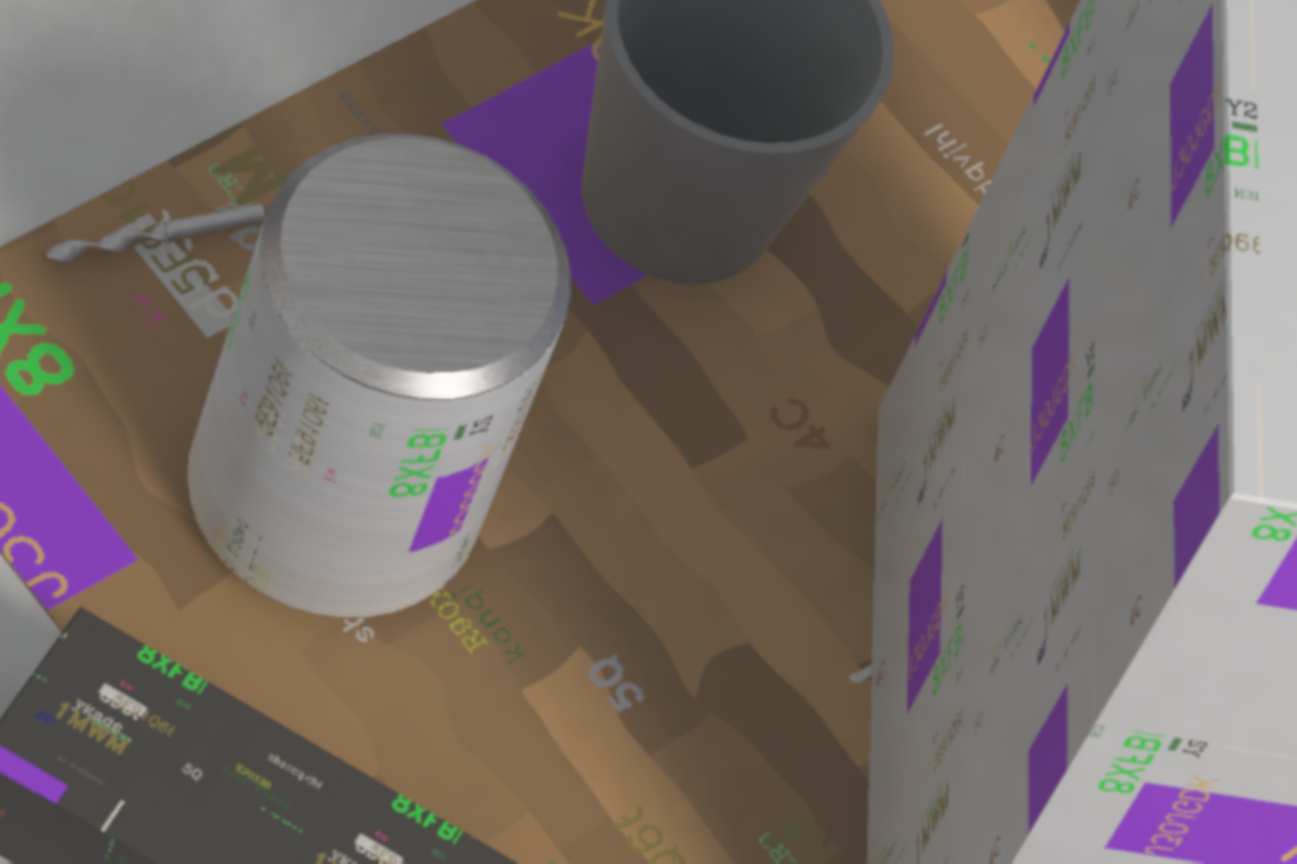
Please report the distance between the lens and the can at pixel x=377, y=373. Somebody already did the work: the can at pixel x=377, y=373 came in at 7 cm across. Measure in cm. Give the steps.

Real span = 7.0 cm (from the question)
Endpoints: (230, 328), (522, 425)
Span in the image = sqrt((522 - 230)**2 + (425 - 328)**2) = 308 px
Focal length ~ 6000 px
Distance from the camera = focal length * real span / span in the image = 6000 * 7.0 / 308 = 136.4 cm
